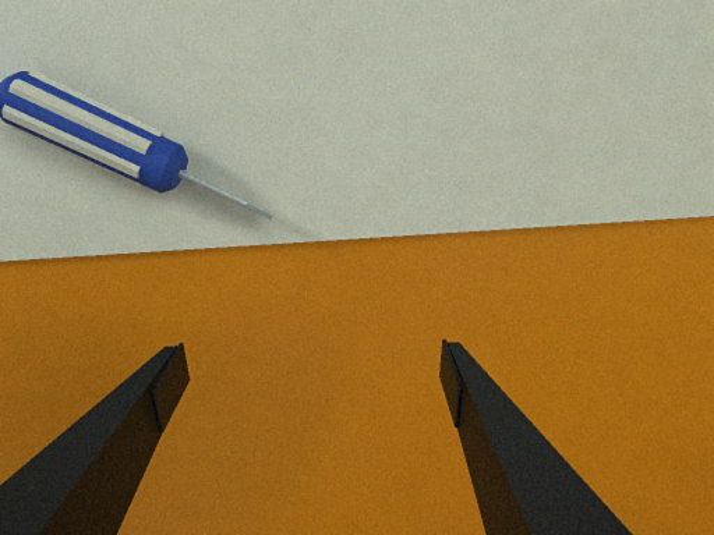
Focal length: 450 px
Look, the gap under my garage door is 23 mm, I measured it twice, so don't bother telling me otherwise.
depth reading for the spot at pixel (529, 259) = 187 mm
